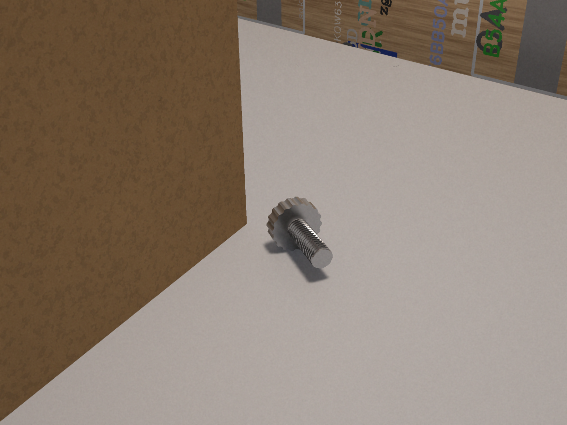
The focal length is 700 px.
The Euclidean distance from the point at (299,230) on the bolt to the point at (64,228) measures 0.105m.
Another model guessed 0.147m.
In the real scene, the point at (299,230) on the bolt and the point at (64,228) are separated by 0.105m, point to point.
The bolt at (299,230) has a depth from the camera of 0.301m.
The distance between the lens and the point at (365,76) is 0.517m.
